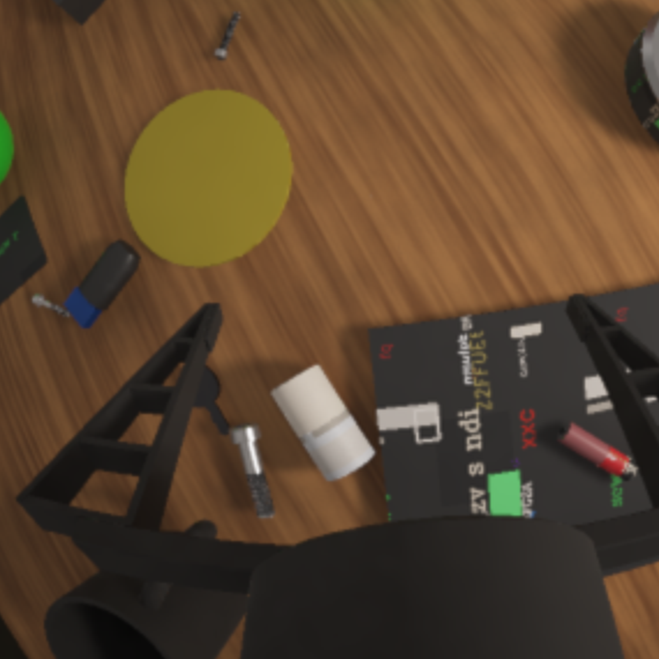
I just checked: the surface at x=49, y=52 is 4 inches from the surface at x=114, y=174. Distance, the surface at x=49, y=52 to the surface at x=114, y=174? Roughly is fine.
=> 4 inches
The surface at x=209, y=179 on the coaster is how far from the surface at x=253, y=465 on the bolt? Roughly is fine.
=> about 5 inches
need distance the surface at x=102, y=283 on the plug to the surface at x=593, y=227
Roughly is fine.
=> about 8 inches
